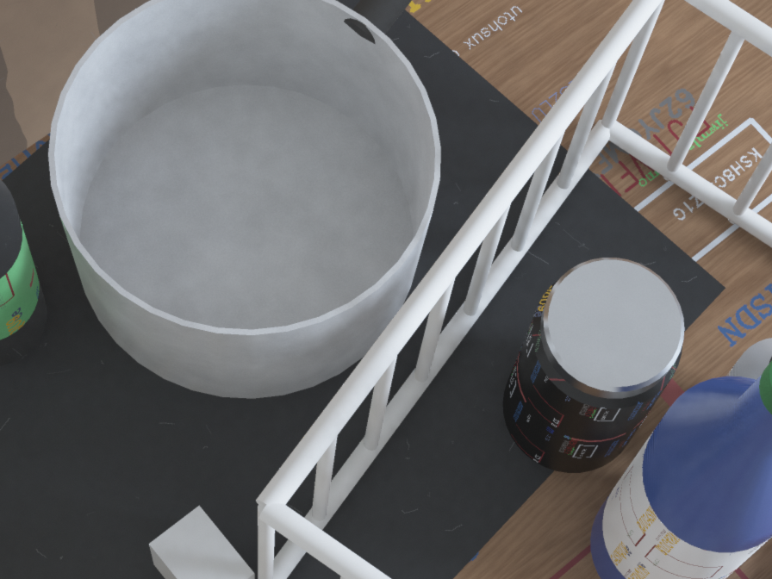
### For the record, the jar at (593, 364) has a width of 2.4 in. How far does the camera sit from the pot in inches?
35.8

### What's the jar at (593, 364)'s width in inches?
2.4

